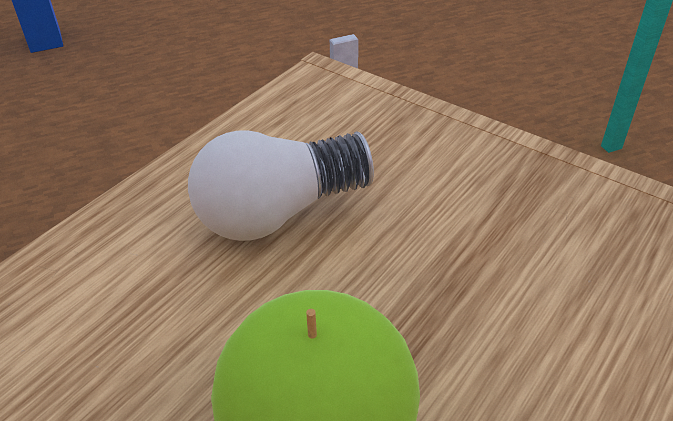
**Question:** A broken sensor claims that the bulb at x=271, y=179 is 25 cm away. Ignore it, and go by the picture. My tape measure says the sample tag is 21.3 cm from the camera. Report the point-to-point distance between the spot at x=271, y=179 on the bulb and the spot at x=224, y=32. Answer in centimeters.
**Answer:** 337.4

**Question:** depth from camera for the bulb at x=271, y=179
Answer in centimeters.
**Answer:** 27.2

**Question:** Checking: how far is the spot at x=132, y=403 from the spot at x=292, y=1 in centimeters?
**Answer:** 369.8

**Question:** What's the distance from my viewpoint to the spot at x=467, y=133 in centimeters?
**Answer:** 35.6

